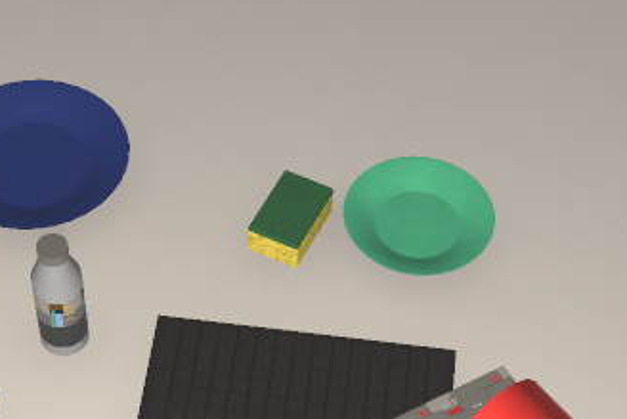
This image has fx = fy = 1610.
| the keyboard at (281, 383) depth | 1.57 m |
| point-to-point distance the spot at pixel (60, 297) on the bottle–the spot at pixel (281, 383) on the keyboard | 0.23 m |
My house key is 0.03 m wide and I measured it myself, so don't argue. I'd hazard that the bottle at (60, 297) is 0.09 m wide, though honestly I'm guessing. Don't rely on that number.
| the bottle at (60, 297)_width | 0.05 m |
